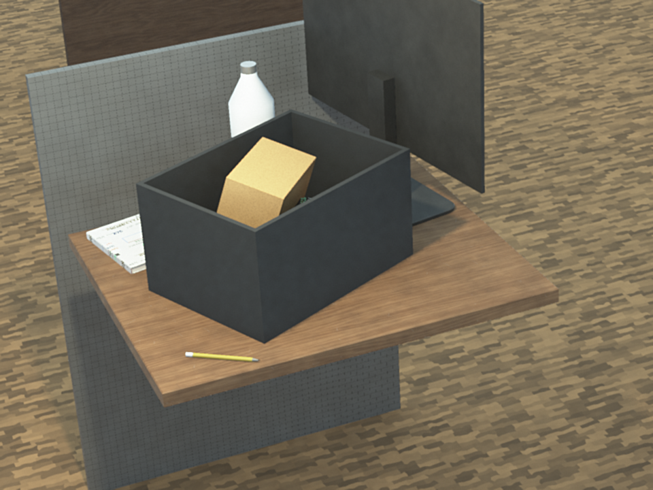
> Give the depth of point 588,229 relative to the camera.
15.2 feet
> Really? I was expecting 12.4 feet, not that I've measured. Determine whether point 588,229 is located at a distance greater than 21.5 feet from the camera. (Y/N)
N
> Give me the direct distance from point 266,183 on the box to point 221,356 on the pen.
1 foot
